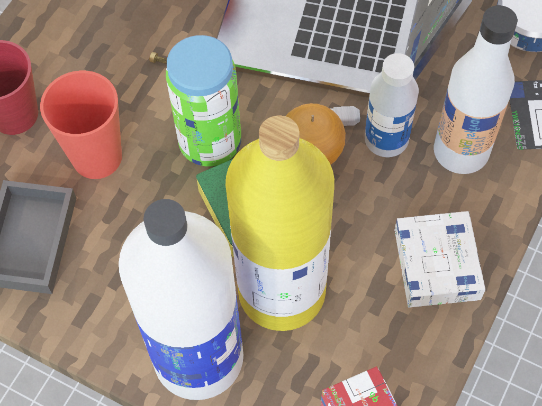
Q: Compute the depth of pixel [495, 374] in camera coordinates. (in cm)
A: 183.2
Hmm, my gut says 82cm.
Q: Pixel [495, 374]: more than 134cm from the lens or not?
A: Yes.
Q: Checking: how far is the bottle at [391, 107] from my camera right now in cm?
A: 104.1
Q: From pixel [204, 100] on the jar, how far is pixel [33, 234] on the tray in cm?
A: 23.9
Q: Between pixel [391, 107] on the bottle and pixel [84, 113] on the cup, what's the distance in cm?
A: 32.1
